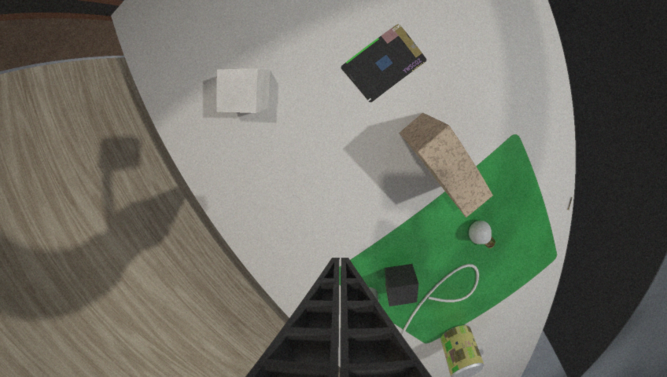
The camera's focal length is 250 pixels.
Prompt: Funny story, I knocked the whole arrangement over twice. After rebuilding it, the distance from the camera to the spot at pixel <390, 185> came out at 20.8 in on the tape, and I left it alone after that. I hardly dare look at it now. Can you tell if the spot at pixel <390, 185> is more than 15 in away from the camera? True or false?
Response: true

